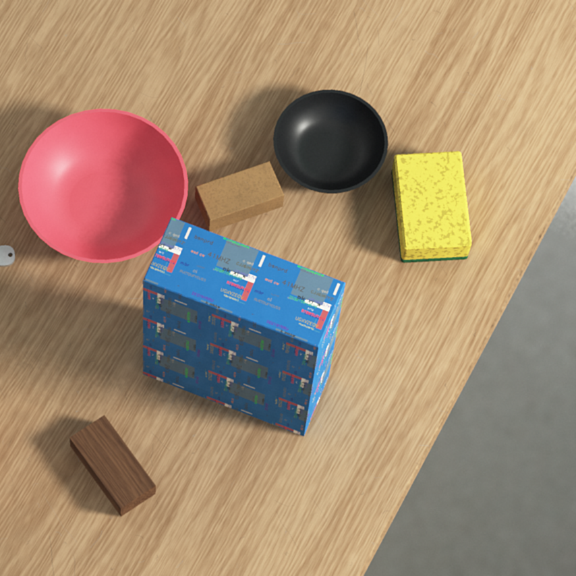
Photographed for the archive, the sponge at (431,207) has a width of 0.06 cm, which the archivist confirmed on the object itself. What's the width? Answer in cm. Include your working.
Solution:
0.06 cm can't be right, so I'll go by the picture.
Distance ≈ 234.2 cm
Edge pixels: (395, 210), (466, 203)
Size in the image = sqrt((466 - 395)^2 + (210 - 203)^2) = 71 px
Focal length ≈ 2690 px
Actual size = distance * size in the image / focal length = 234.2 * 71 / 2690 = 6.2 cm
